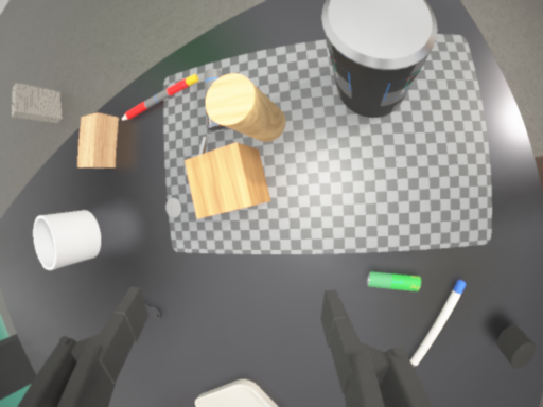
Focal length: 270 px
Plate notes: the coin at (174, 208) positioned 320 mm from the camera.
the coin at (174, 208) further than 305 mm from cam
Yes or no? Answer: Yes.
